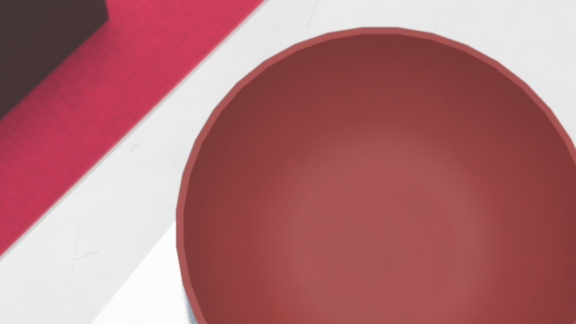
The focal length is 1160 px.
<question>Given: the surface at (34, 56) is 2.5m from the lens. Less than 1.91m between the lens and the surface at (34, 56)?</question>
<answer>Nope</answer>
